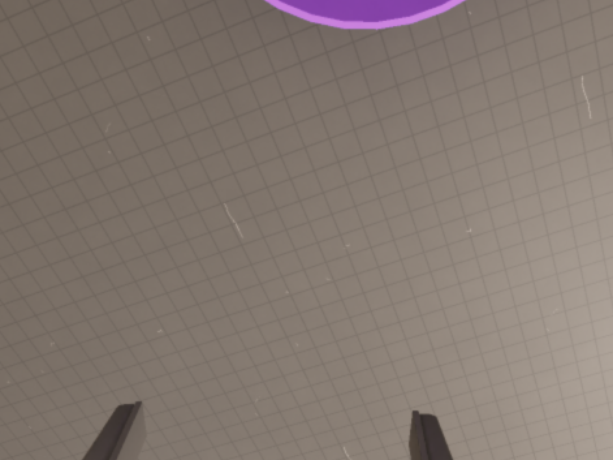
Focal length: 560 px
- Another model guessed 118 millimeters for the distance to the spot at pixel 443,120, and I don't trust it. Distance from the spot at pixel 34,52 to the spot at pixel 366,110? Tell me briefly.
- About 192 millimeters.
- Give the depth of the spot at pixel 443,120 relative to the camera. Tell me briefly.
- Close to 333 millimeters.
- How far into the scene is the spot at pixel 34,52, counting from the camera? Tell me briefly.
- About 322 millimeters from the camera.
